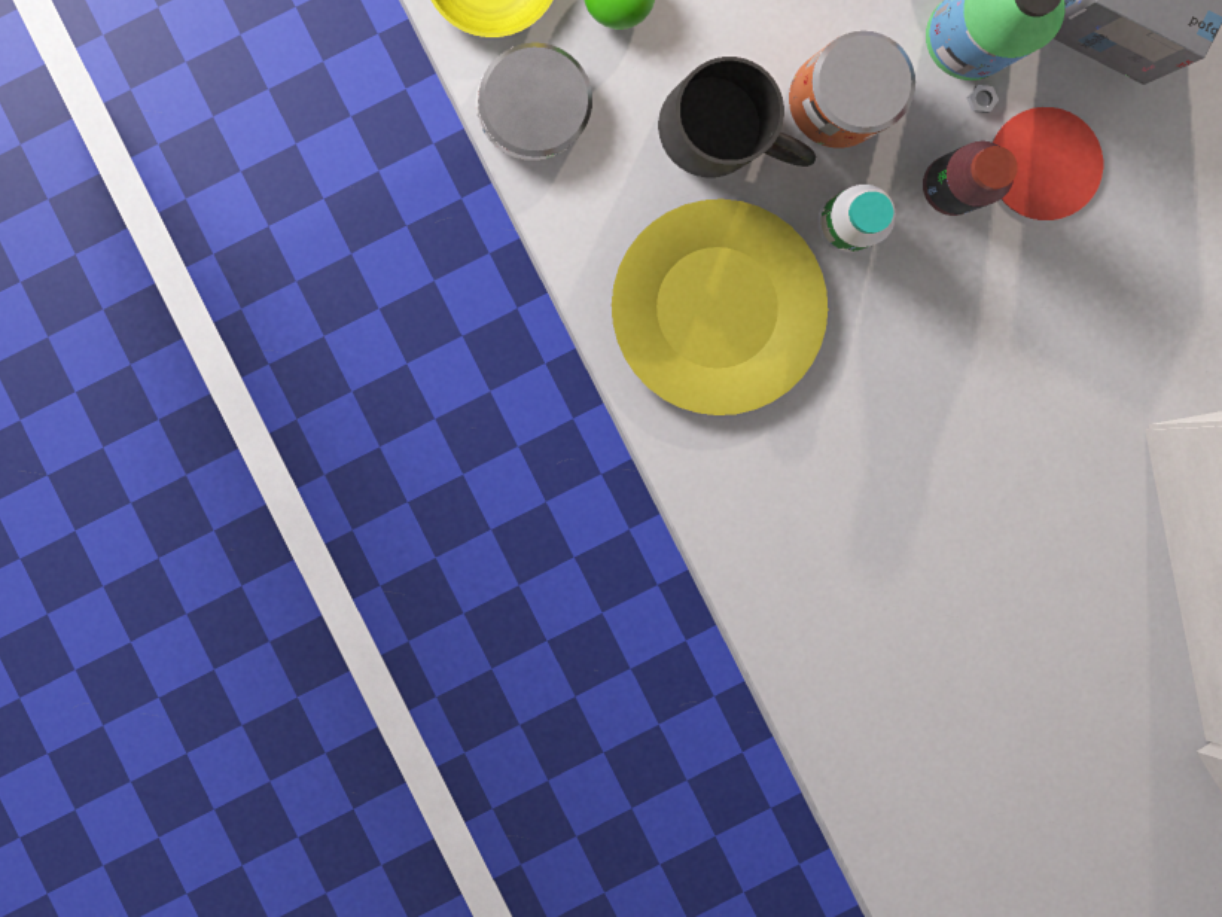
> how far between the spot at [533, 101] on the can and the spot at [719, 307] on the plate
About 0.21 metres, straight-line.
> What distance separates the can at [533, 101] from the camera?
Roughly 2.28 metres from the viewpoint.
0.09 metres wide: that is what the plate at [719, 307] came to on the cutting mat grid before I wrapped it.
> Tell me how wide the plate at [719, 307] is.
0.09 metres wide.
